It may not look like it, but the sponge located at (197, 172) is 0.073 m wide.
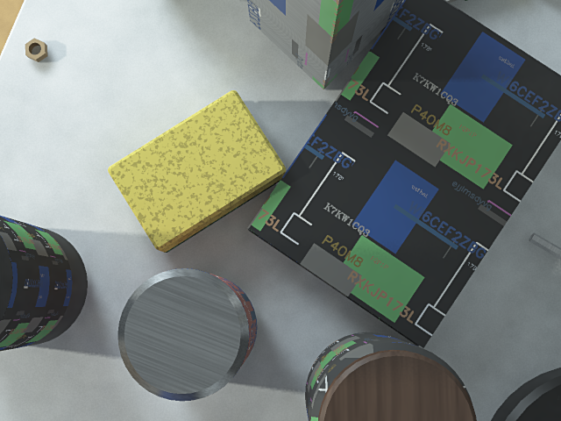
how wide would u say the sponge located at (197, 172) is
0.073 m wide.
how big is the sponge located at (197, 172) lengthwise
It's 0.107 m long.
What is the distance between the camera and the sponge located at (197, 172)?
Depth: 0.6 m.
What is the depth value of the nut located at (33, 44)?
Depth: 0.642 m.
